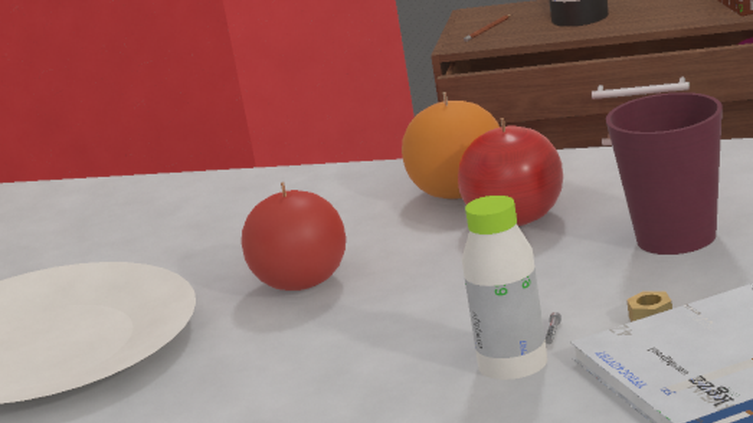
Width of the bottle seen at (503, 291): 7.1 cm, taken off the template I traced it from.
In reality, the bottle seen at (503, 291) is 7.1 cm wide.
